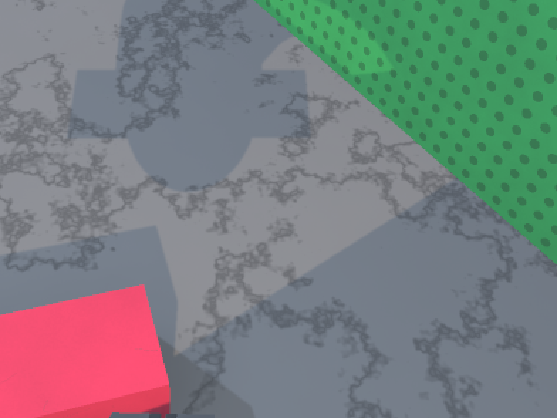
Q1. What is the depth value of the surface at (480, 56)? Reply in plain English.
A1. Roughly 21 in.

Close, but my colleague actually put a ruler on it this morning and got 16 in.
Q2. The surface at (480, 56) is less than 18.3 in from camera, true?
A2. Yes

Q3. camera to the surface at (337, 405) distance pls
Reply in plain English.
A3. Depth: 7.5 in.

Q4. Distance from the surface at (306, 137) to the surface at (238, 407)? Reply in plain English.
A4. Straight line: 4.4 in.

